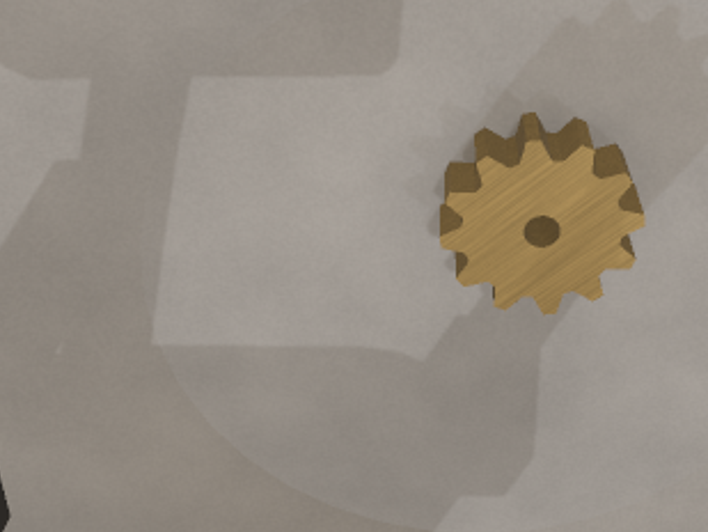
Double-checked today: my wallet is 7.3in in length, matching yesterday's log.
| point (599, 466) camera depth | 8.9in |
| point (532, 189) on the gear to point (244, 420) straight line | 3.4in |
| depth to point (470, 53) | 6.9in |
